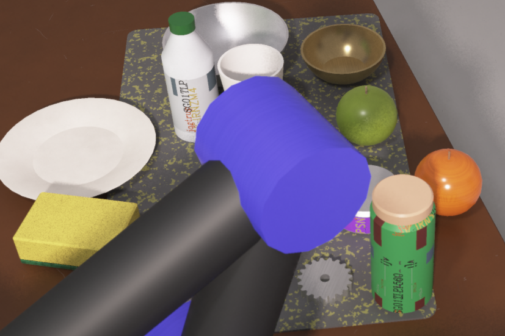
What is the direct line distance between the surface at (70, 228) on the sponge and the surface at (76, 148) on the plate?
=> 18 cm
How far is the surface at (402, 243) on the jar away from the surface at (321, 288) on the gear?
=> 13.4 cm
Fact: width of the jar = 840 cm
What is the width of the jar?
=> That 840 cm doesn't fit this picture. I'd estimate 6.3 cm.
